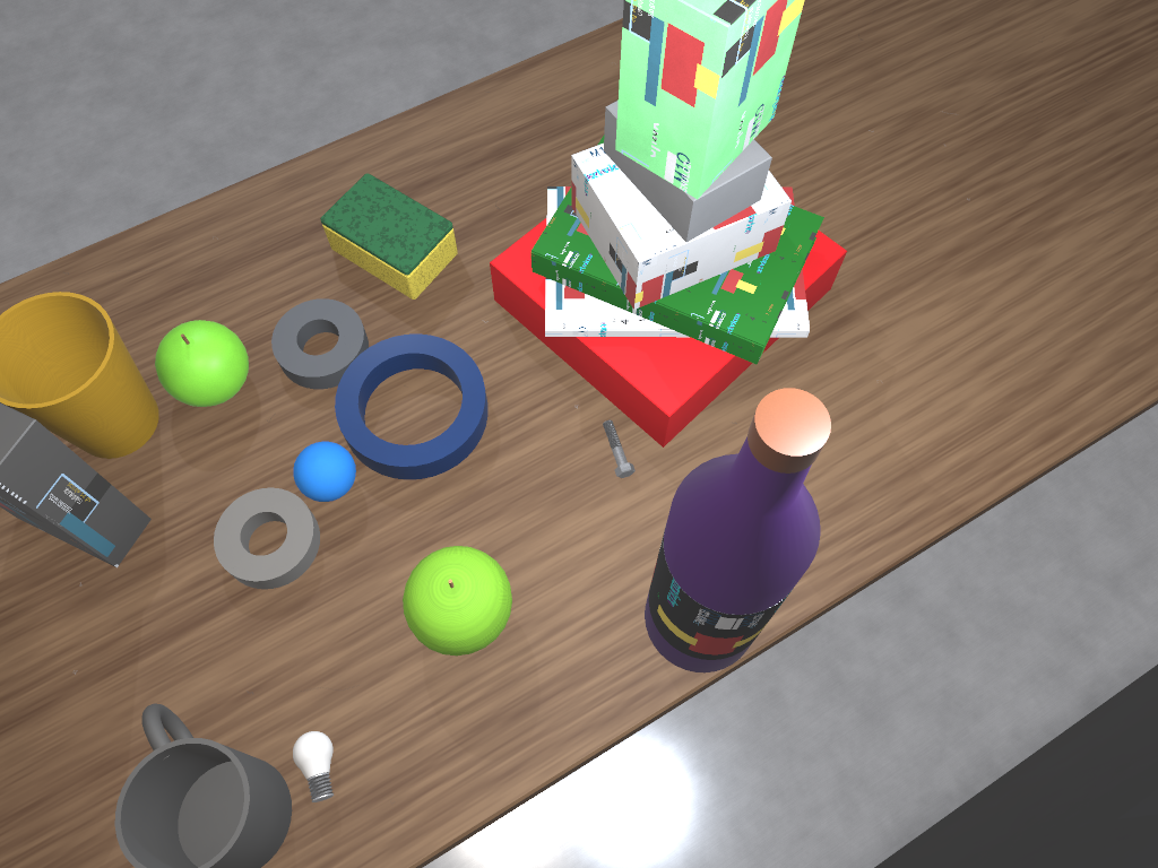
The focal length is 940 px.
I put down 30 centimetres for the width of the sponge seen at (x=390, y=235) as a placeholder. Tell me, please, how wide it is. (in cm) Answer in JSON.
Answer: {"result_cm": 6.6}
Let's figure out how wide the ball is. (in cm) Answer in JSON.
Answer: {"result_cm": 4.2}
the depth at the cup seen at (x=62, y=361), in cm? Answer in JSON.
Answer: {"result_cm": 67}
